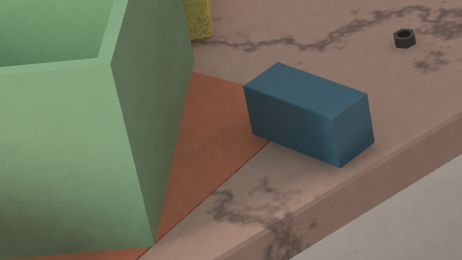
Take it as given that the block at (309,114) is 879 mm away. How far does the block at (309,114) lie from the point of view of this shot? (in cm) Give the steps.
Distance from the camera ≈ 87.9 cm (as stated)
So the depth is 87.9 cm.
